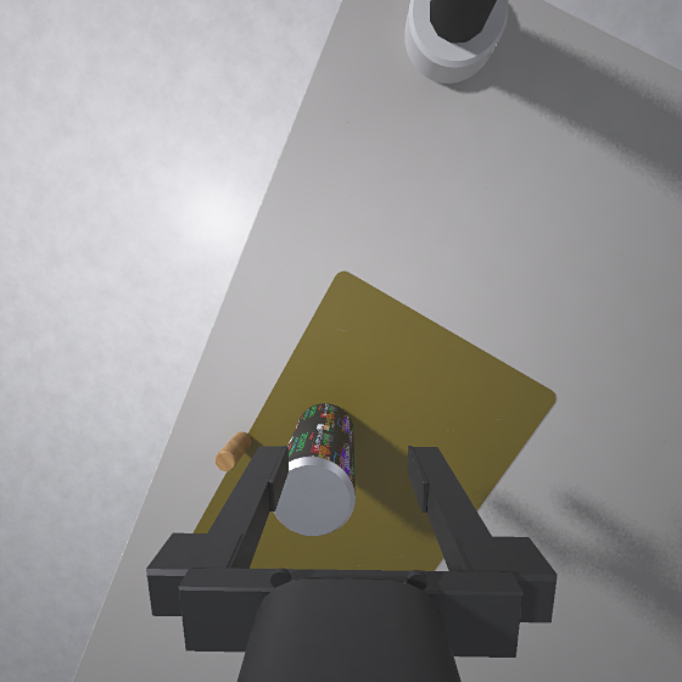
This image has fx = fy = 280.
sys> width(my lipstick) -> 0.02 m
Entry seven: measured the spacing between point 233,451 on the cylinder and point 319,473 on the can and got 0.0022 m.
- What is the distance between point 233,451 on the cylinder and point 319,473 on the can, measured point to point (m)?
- That 0.0022 m doesn't fit this picture. I'd estimate 0.132 m.
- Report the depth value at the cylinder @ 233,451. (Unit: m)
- Looks like 0.292 m.
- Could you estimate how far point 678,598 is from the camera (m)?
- Point 678,598 sits about 0.346 m away.
